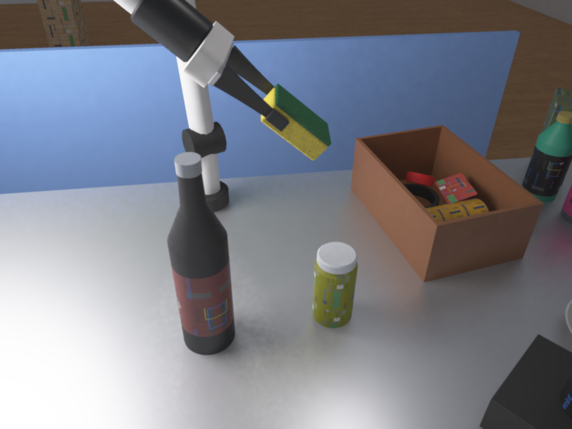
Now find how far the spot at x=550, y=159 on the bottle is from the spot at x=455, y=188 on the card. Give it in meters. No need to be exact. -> Roughly 0.21 metres.
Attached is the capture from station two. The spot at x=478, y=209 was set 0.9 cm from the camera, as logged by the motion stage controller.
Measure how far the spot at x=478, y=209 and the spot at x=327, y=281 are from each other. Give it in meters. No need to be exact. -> Roughly 0.37 metres.
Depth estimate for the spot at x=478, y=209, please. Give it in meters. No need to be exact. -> Roughly 0.9 metres. The 0.9 cm figure must have the wrong number or unit.
